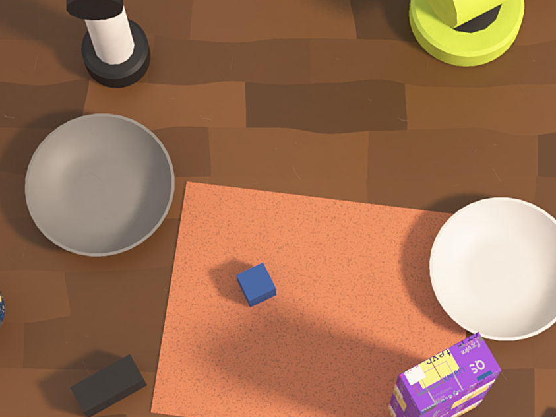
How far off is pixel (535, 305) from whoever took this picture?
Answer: 1.58 m.
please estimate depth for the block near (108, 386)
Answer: 1.53 m.
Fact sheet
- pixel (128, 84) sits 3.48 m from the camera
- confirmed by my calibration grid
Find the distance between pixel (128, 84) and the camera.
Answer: 3.48 m.
